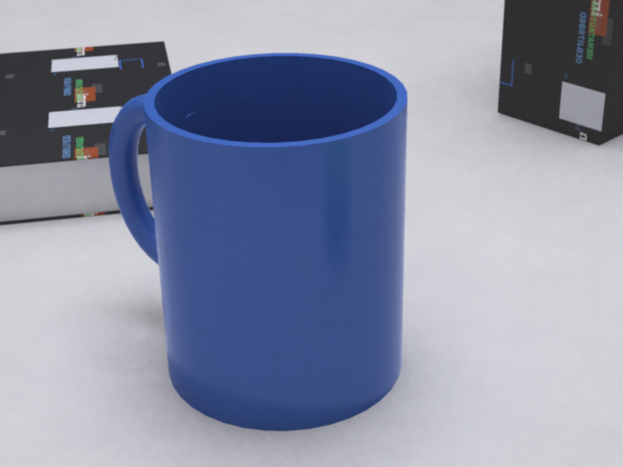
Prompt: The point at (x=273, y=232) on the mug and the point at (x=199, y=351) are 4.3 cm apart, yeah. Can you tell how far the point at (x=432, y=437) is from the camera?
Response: 28.2 cm

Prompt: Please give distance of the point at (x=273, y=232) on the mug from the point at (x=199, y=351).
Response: 4.3 cm

